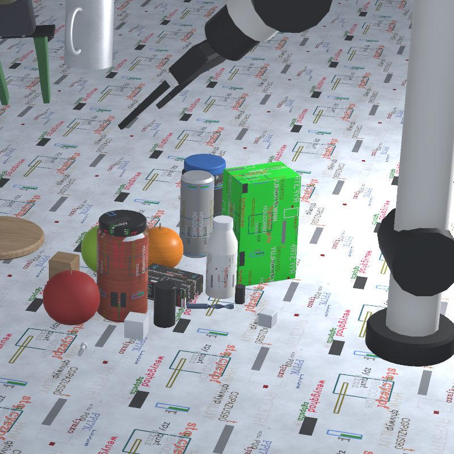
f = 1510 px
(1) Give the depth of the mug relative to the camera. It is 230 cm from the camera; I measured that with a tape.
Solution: 230 cm
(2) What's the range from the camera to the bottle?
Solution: about 226 cm
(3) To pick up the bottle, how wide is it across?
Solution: about 5 cm
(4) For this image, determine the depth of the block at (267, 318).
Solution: about 219 cm
